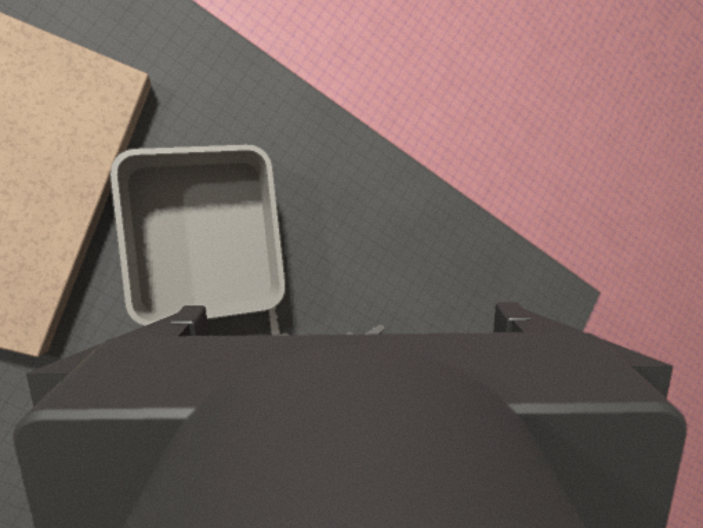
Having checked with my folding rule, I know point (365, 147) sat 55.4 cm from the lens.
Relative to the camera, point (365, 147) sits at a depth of 55.4 cm.
